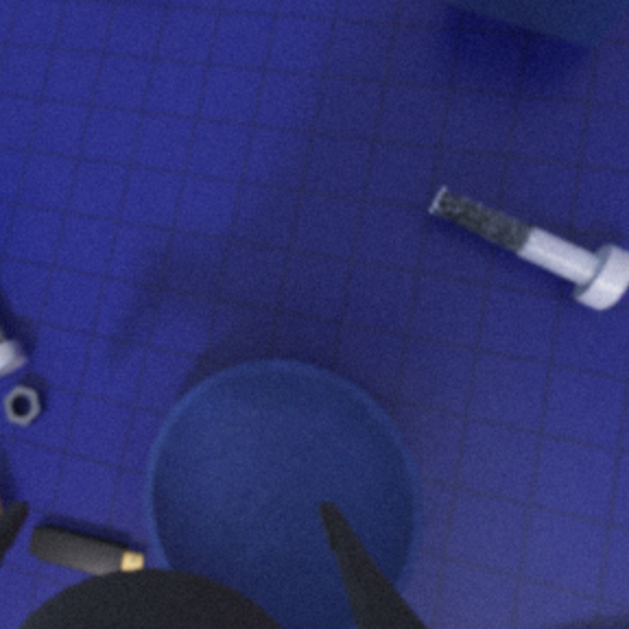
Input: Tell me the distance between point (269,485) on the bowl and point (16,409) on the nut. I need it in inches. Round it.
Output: 4 inches.
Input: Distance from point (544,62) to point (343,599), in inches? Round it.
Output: 7 inches.
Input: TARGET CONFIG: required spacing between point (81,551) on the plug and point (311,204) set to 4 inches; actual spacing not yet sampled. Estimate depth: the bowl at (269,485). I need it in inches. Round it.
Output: 8 inches.
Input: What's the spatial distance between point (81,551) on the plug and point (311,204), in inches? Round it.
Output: 6 inches.
